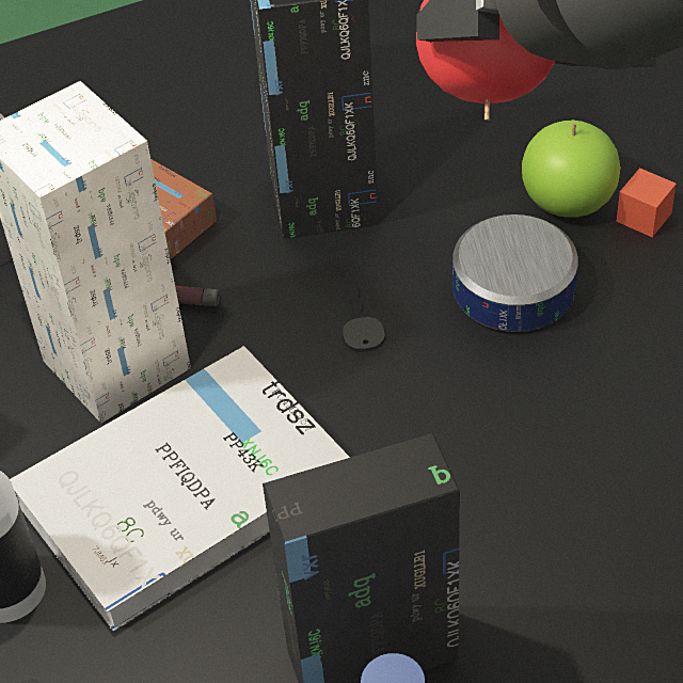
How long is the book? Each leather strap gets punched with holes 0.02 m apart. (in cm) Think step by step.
Depth: about 95.6 cm
Edge pixels: (58, 557), (299, 404)
Span in the image = sqrt((299 - 58)^2 + (557 - 404)^2) = 285 px
Focal length: about 1570 px
Real span = depth * span in the image / focal length = 95.6 * 285 / 1570 = 17.4 cm
